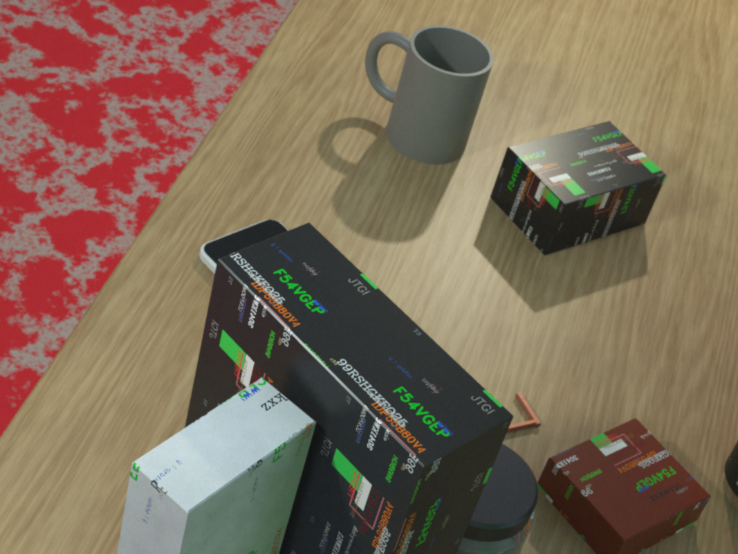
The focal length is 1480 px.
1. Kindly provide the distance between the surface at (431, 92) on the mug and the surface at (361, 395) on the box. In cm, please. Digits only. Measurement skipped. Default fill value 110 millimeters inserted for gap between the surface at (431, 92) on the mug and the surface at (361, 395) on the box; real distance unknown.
48.1
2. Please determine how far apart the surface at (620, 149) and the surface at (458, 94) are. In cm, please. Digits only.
13.6
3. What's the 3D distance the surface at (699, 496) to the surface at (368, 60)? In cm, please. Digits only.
45.1
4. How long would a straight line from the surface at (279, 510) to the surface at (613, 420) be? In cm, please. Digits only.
33.4
